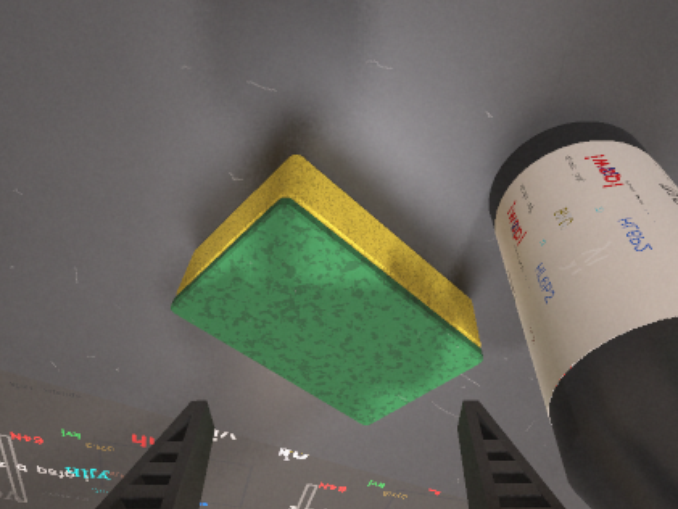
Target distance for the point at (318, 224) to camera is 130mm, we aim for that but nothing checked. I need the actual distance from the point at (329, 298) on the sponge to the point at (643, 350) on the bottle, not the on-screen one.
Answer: approximately 108mm
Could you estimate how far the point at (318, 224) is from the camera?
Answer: approximately 175mm
